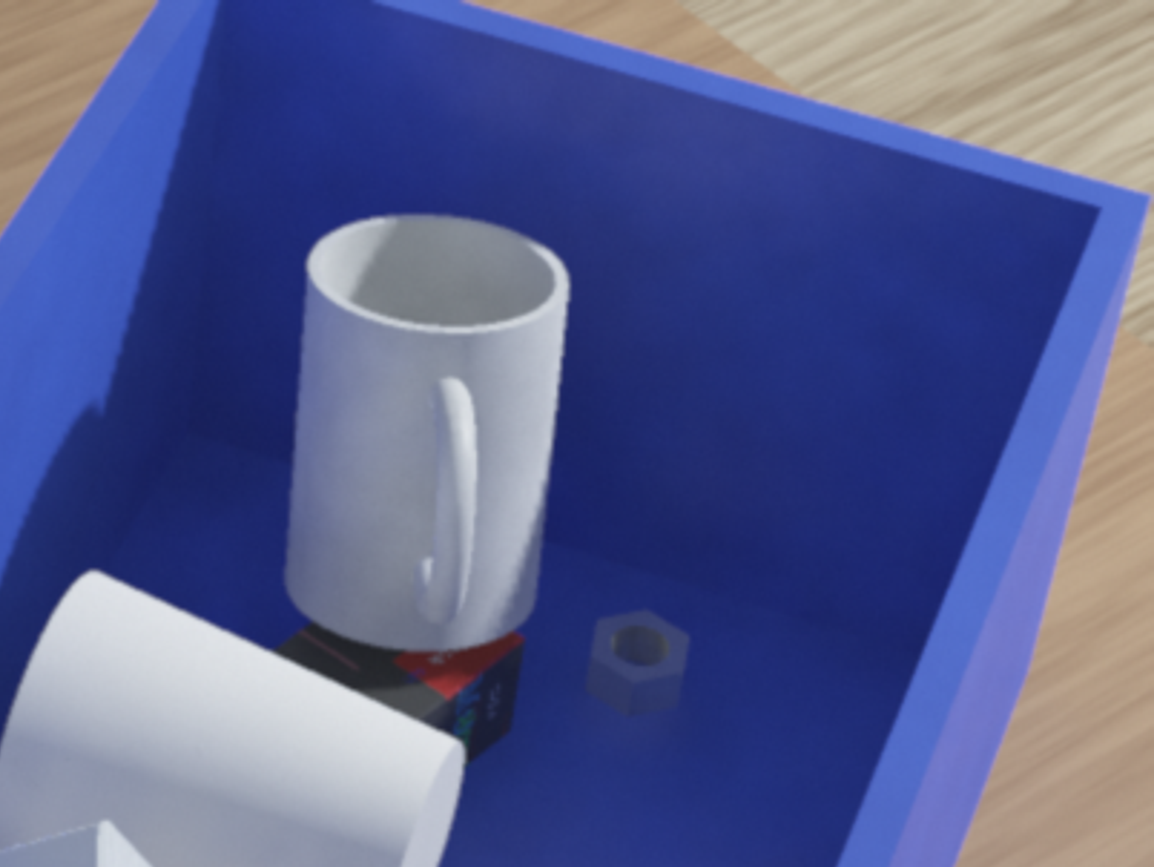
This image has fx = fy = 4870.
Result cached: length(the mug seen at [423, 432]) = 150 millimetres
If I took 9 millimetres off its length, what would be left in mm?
141 millimetres.
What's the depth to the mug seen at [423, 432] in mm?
1625 millimetres.
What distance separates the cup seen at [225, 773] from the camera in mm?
1520 millimetres.
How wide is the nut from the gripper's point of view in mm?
32 millimetres.
